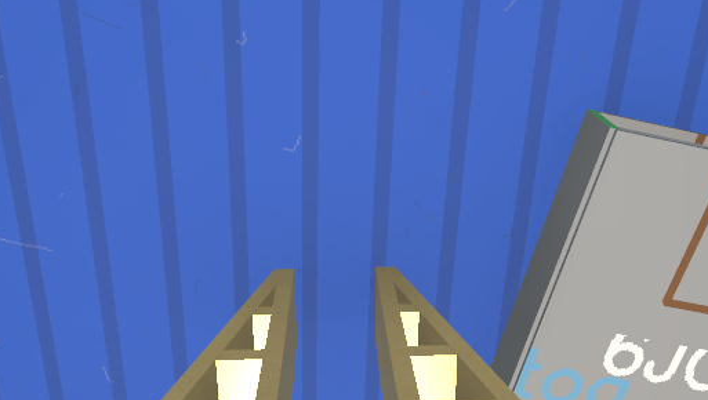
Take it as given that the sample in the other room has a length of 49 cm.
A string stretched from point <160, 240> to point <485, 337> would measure 7.6 cm.
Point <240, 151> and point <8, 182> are 4.8 cm apart.
